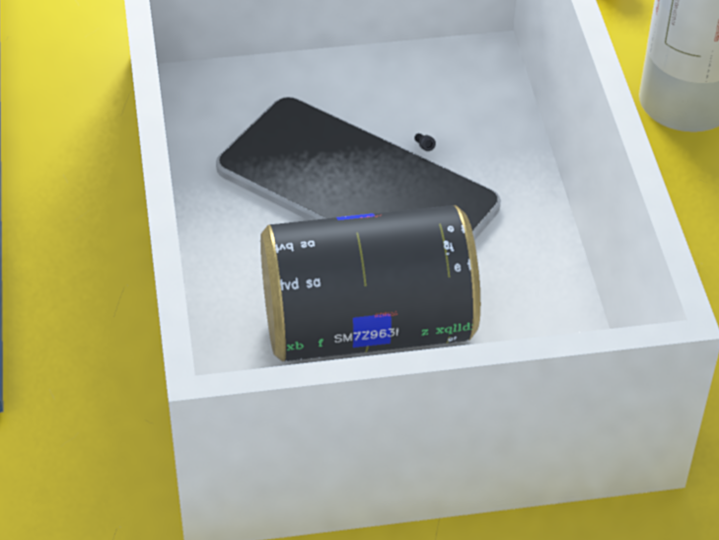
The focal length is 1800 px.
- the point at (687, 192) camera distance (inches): 42.5
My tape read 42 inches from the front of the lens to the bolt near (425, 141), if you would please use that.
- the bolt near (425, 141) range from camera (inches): 42
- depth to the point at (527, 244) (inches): 40.7
